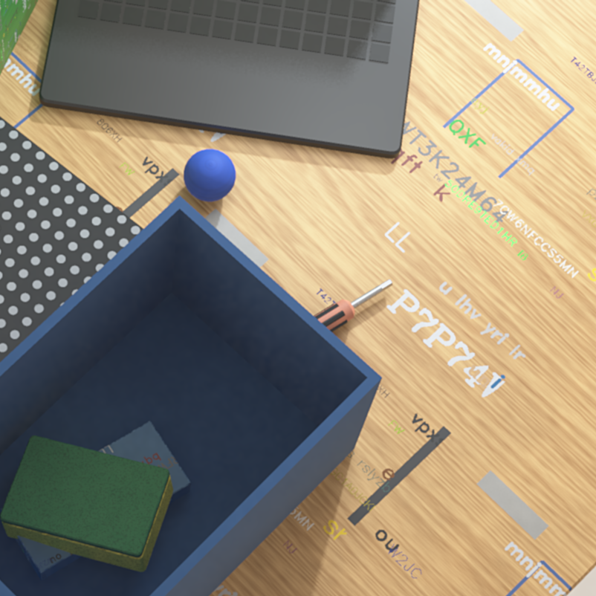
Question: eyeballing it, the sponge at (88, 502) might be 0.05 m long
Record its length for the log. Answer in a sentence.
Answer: The span of the sponge at (88, 502) along its longest direction is 0.12 m.

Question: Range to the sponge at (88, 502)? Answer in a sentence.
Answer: Relative to the camera, the sponge at (88, 502) sits at a depth of 1.57 m.

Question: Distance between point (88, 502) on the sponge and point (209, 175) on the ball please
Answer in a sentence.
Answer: The distance from point (88, 502) on the sponge to point (209, 175) on the ball is 0.29 m.

